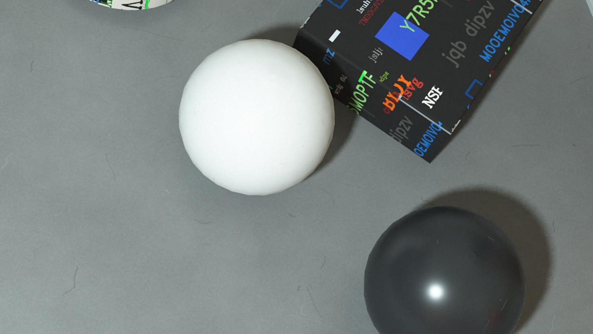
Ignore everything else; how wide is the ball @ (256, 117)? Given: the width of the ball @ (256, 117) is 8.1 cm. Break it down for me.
Actual size: about 8.1 cm, as given
No estimate is needed, so the answer is 8.1 cm.
